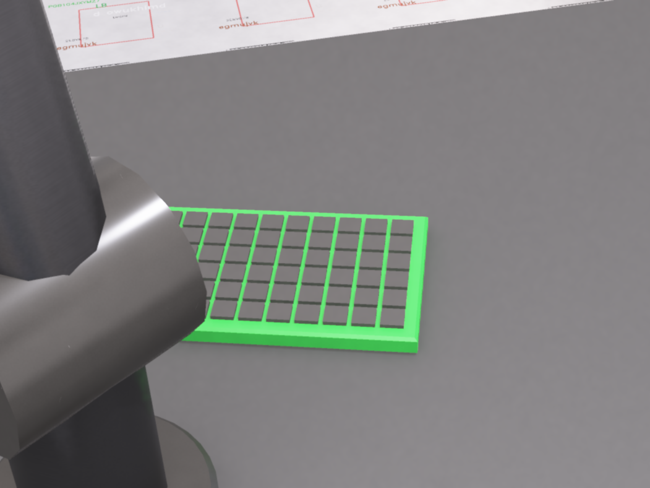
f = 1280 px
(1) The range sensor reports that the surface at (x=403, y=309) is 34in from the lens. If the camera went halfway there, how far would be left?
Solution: It works out to 17in.
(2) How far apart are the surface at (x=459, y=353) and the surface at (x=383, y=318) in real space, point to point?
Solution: It comes to 2.2in.
